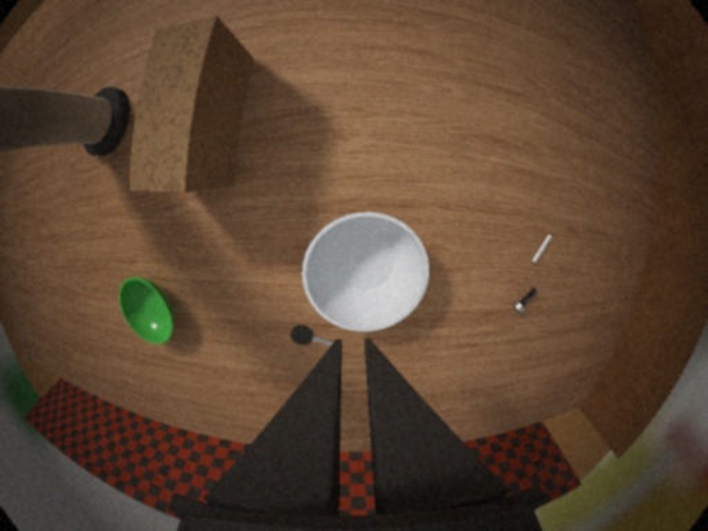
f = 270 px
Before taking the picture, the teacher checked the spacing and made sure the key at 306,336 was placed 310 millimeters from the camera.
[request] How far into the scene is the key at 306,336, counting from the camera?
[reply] The stated value is 310 millimeters.
